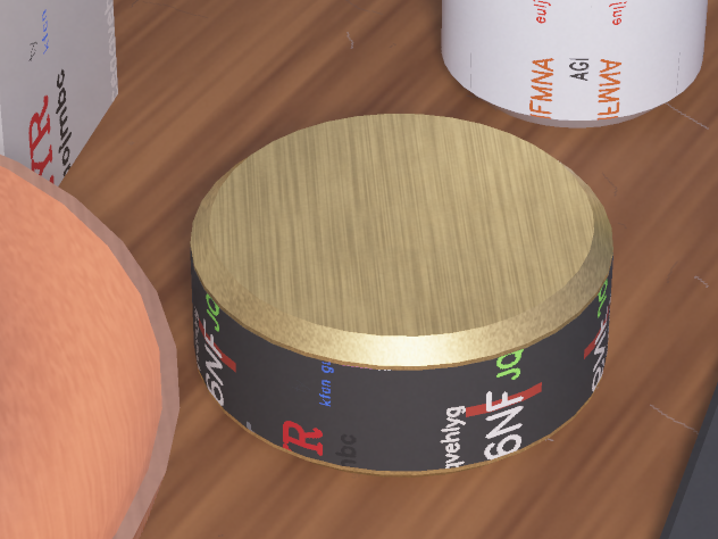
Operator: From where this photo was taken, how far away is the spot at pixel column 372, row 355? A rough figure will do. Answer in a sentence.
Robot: The spot at pixel column 372, row 355 sits about 56 centimetres away.
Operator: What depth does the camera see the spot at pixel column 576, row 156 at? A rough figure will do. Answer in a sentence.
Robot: That's 67 centimetres.
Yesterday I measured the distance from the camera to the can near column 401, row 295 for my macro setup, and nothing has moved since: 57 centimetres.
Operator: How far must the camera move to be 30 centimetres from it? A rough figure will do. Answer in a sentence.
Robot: That would be 27 centimetres.
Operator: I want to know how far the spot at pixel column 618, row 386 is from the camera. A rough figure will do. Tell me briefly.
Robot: Depth: 60 centimetres.
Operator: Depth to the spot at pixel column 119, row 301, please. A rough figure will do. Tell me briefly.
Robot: Depth: 53 centimetres.
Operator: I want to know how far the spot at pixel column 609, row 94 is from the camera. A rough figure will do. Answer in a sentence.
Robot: It's 67 centimetres away.
